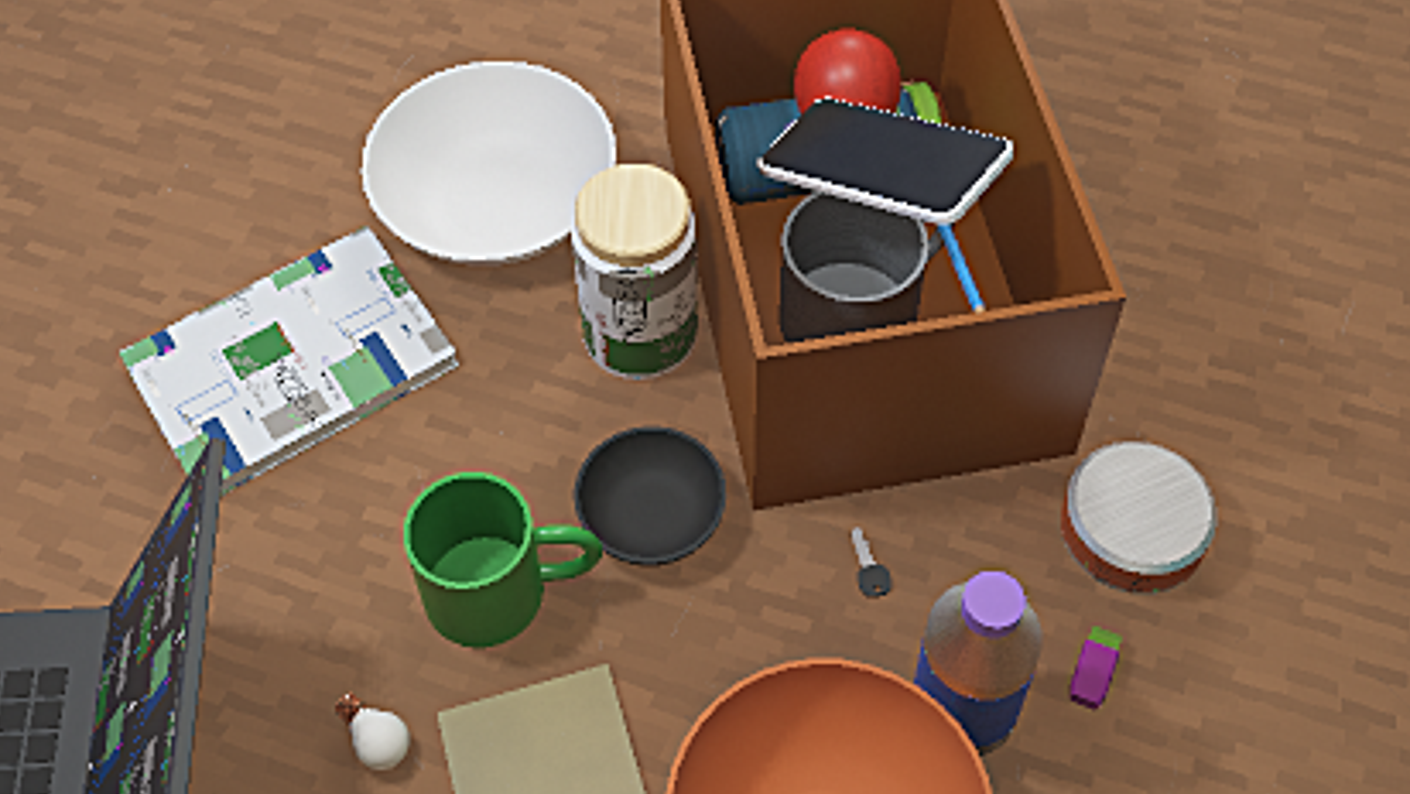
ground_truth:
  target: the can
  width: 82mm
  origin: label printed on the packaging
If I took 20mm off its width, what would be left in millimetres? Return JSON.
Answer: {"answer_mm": 62}
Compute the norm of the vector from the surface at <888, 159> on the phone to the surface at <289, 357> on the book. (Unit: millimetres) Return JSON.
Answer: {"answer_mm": 392}
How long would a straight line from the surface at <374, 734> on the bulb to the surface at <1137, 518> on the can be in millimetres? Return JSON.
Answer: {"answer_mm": 440}
